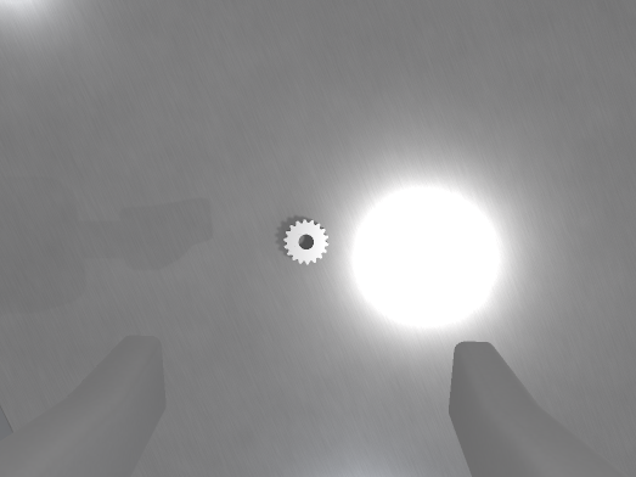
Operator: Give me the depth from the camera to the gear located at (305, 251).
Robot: 34cm
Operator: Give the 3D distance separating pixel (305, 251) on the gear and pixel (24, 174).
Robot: 18cm
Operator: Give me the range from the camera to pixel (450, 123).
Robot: 36cm
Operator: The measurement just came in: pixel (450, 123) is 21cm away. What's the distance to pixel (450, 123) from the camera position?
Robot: 21cm
